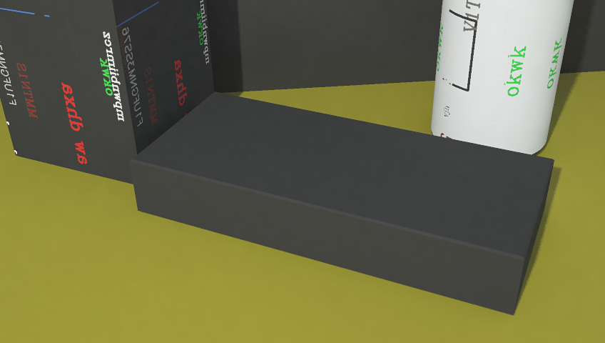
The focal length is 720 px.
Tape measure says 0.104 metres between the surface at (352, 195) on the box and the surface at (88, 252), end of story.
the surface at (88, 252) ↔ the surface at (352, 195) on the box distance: 0.104 metres
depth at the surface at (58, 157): 0.324 metres
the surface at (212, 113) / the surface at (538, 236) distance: 0.145 metres
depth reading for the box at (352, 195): 0.26 metres
